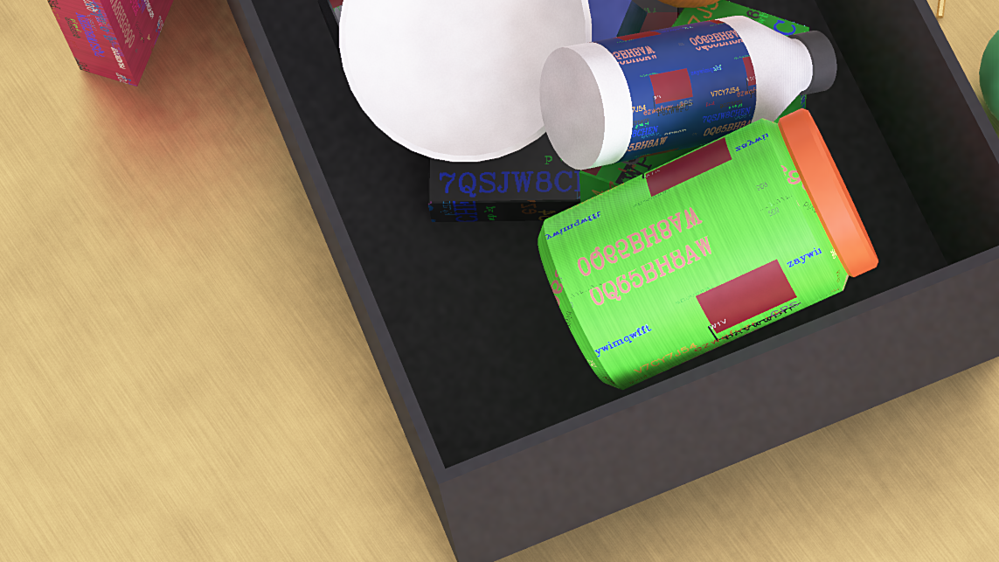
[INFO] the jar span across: 0.085 m
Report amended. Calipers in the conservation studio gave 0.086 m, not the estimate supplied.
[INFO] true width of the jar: 0.086 m
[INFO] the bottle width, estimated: 0.057 m
